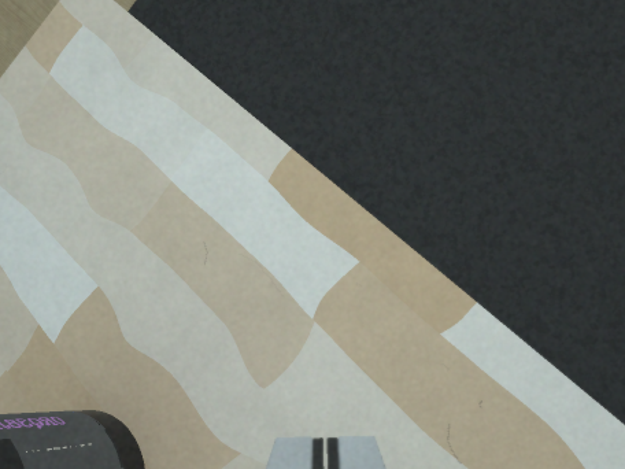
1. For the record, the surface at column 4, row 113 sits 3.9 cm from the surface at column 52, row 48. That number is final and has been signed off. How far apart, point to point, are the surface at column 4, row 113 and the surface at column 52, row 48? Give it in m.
0.039 meters
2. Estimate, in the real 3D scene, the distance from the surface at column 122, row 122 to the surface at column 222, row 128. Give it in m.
~0.051 meters
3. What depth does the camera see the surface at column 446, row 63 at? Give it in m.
~0.247 meters
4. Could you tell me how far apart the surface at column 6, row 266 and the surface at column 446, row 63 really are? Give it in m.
~0.213 meters
